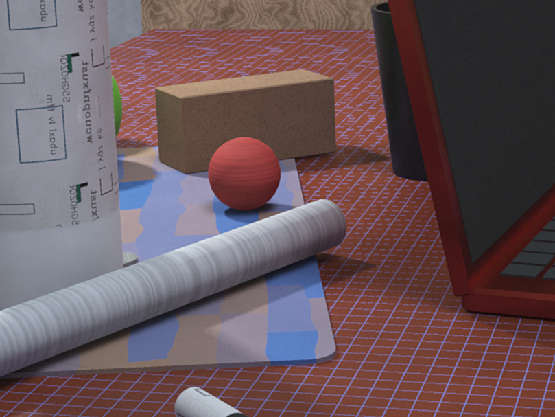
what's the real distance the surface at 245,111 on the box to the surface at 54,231 about 28.9 cm
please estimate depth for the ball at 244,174 about 84.4 cm
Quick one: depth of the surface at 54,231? about 69.3 cm
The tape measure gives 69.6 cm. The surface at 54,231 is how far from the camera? 69.6 cm
